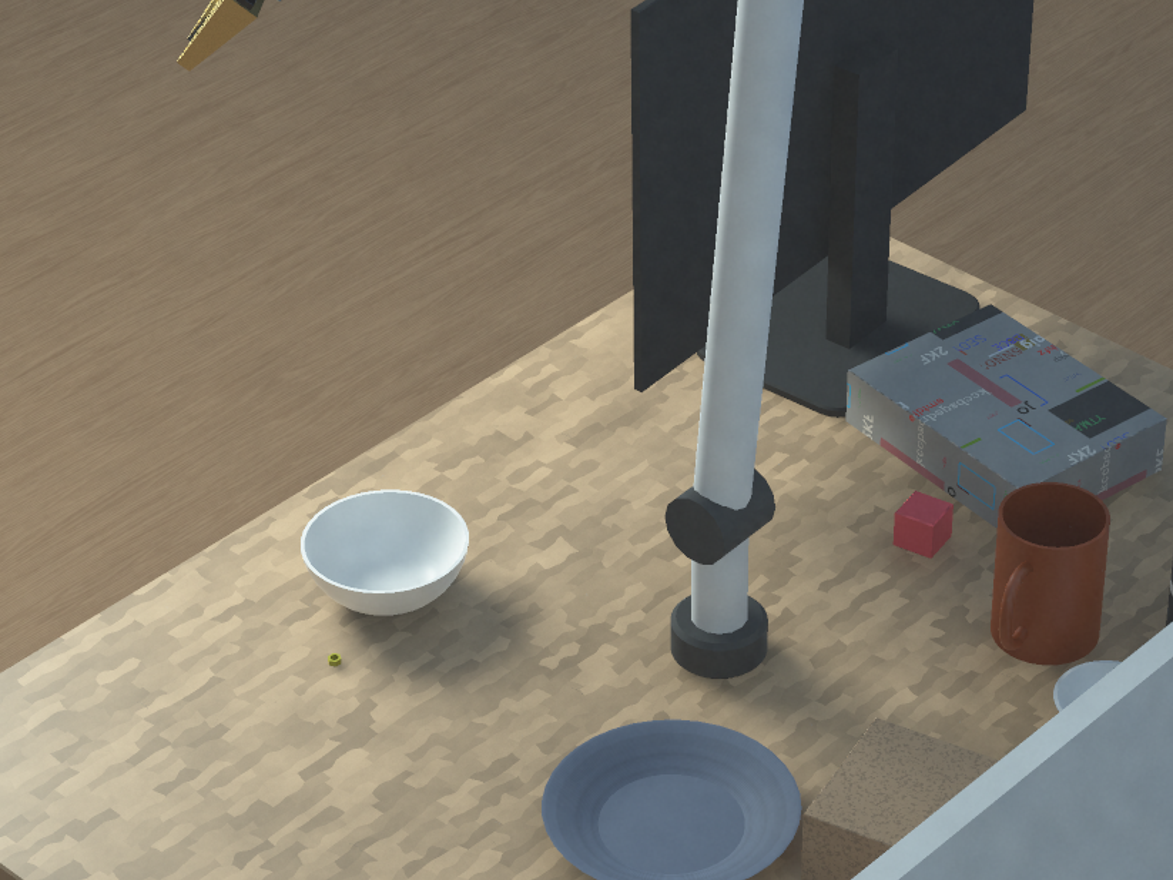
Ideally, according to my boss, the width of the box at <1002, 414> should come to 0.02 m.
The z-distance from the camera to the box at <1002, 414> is 2.79 m.
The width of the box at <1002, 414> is 0.23 m.
